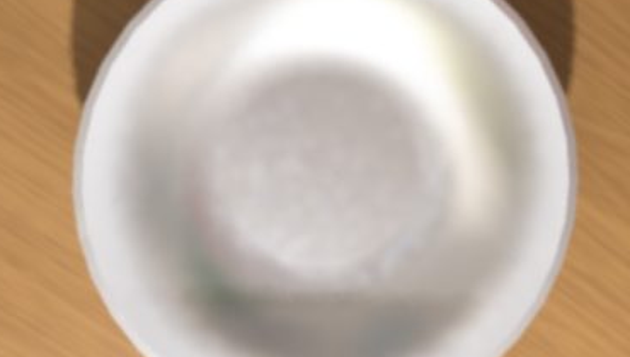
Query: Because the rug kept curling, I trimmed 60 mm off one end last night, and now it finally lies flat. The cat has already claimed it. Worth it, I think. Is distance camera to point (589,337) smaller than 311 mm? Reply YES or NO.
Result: NO.
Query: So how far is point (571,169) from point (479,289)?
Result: ~54 mm.
